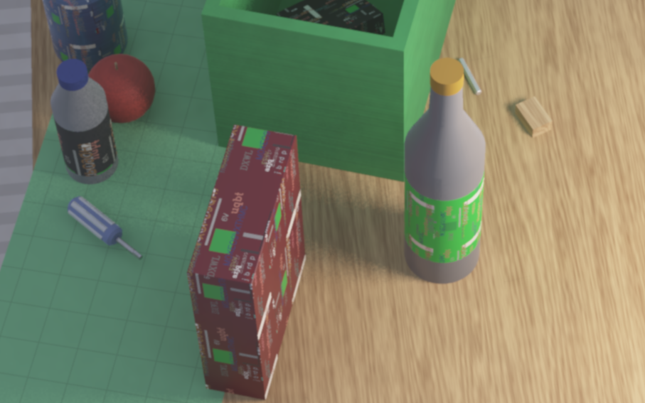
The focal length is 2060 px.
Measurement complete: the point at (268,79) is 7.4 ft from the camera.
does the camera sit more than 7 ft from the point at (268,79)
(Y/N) Y
